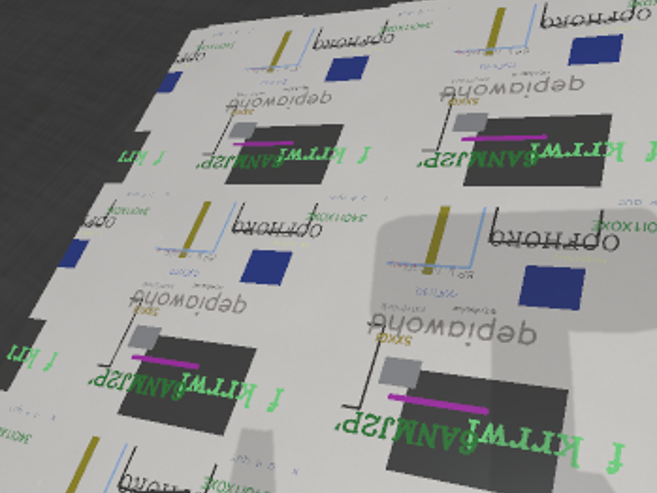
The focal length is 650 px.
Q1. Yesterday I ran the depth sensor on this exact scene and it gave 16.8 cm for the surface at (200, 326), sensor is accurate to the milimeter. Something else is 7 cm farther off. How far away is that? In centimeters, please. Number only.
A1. 23.8

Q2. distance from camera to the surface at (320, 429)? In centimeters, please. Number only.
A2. 13.8

